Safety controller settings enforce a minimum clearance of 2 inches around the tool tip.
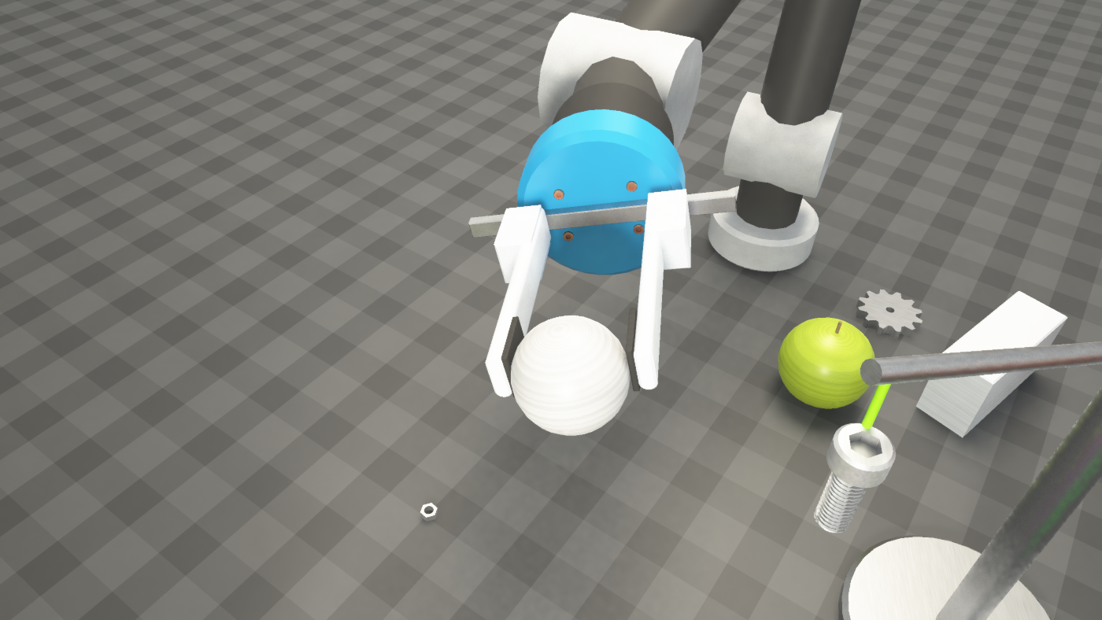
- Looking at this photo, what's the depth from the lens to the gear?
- Estimated at 26 inches.
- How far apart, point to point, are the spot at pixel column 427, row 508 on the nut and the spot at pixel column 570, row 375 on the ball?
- They're about 11 inches apart.
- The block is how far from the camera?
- It's 21 inches away.
